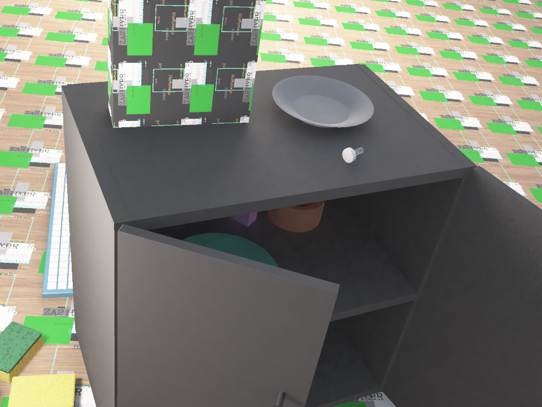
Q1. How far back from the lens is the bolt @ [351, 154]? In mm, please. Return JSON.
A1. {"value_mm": 831}

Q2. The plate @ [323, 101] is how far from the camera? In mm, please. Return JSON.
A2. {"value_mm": 957}

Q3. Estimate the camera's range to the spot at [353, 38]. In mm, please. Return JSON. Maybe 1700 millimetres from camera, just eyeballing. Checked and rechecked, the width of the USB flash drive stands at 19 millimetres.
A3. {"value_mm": 2466}

